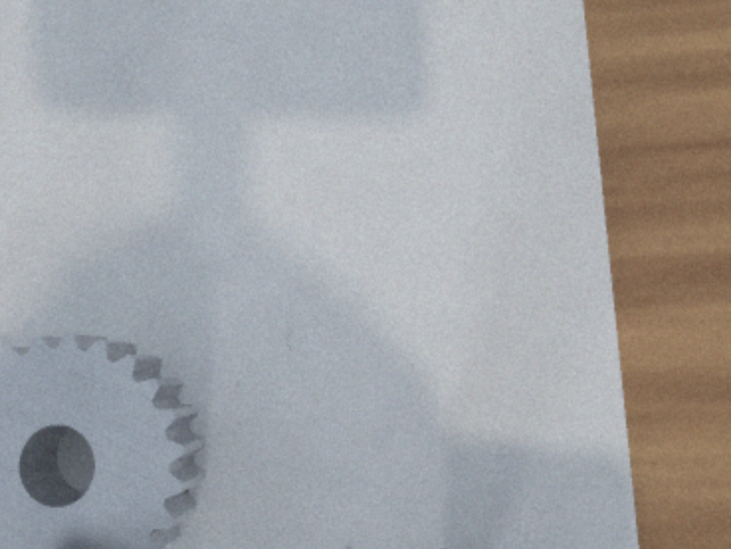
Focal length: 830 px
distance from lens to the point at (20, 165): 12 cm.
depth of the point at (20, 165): 12 cm
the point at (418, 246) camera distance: 12 cm
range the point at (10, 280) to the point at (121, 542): 4 cm
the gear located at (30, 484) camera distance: 11 cm
